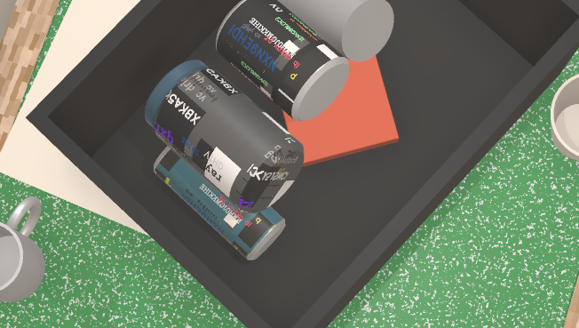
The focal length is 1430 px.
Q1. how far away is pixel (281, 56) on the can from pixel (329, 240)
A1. 0.22m

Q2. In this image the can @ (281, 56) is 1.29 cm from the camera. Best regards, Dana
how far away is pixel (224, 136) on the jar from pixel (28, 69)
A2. 1.14m

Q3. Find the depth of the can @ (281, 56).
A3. Roughly 1.29m. The 1.29 cm figure must have the wrong number or unit.

